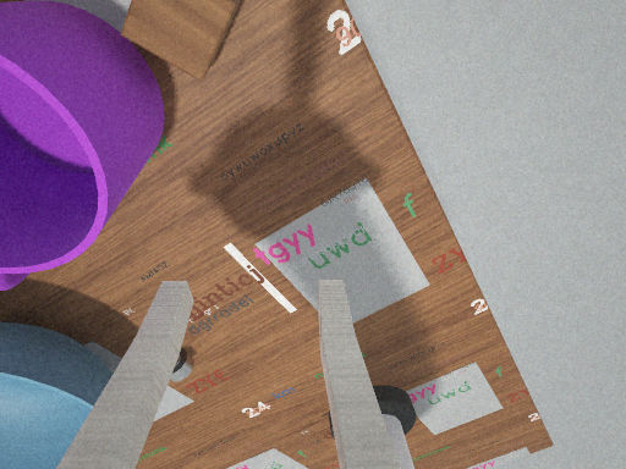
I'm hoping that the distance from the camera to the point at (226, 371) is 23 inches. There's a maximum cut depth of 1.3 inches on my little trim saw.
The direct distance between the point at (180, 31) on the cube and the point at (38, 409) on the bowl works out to 13 inches.
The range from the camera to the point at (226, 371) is 13 inches.
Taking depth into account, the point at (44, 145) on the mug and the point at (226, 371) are 9 inches apart.
